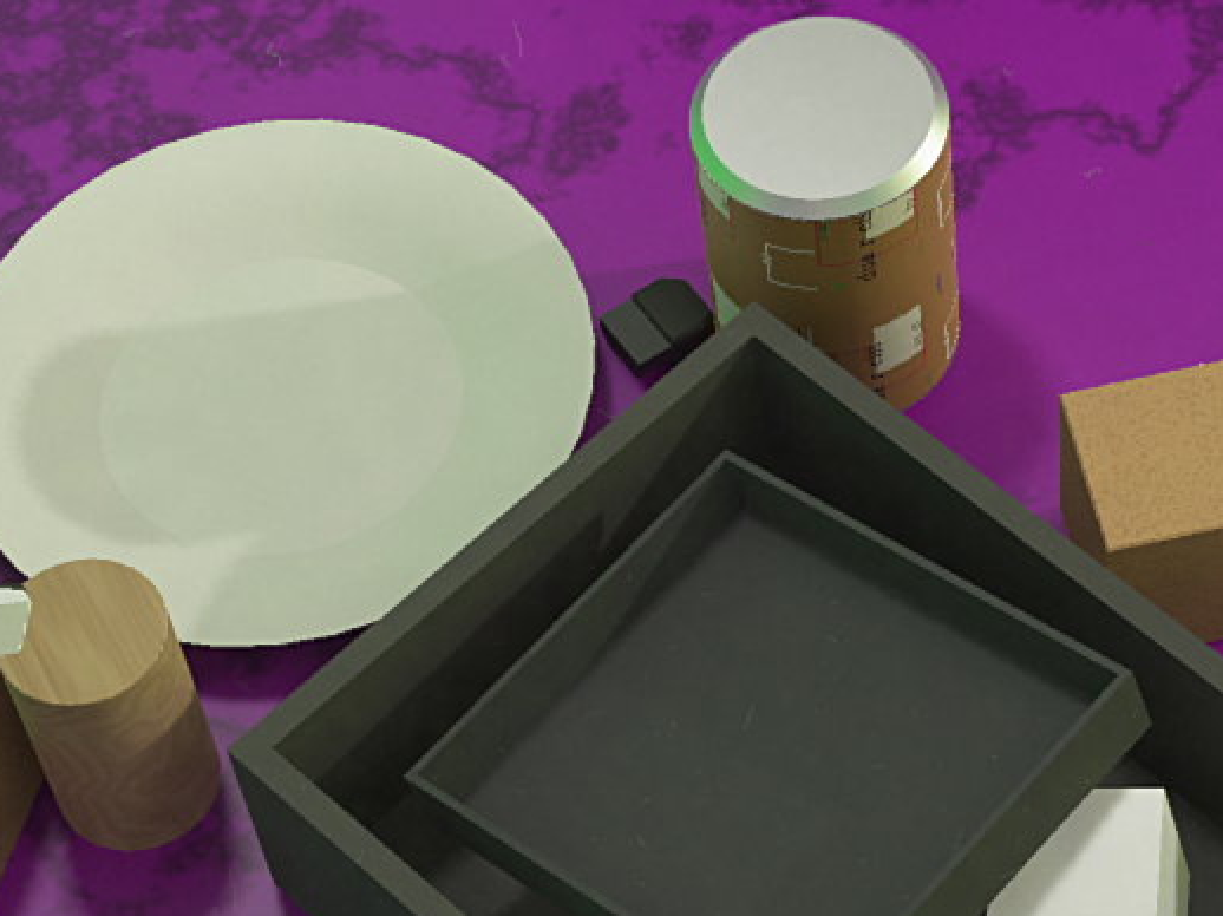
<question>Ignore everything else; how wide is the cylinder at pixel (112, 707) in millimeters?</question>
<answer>45 mm.</answer>
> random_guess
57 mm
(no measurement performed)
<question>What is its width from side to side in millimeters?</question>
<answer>45 mm.</answer>
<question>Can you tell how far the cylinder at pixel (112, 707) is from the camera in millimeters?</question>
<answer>1105 mm.</answer>
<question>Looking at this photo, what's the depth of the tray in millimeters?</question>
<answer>1105 mm.</answer>
